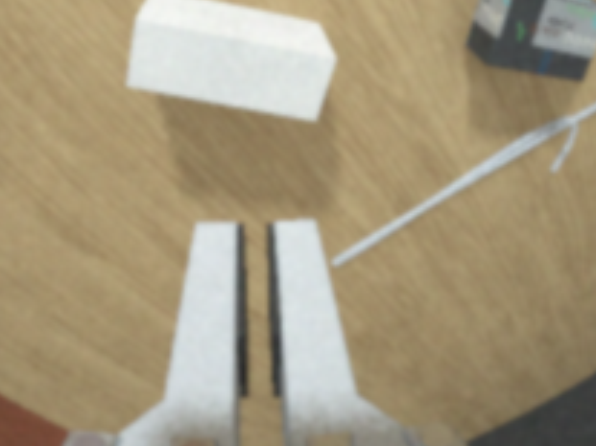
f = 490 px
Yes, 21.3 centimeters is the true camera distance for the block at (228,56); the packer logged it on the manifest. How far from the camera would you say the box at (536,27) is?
24.1 centimeters
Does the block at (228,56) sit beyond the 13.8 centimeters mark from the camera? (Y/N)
Y
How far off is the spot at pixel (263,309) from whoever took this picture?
42 centimeters
